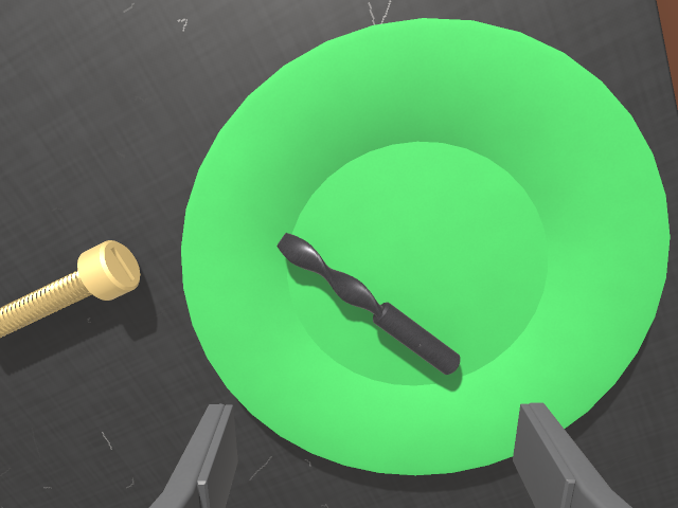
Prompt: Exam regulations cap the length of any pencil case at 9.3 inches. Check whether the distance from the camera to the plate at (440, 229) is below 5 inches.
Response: No

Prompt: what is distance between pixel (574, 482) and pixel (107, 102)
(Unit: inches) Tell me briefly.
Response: A straight line from pixel (574, 482) to pixel (107, 102) would be 7.8 inches long.

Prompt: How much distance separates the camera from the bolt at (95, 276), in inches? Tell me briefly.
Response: The camera is separated from the bolt at (95, 276) by 7.2 inches.

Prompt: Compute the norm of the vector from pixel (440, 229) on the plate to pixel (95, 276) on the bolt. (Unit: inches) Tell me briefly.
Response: From pixel (440, 229) on the plate to pixel (95, 276) on the bolt it is 5.5 inches.

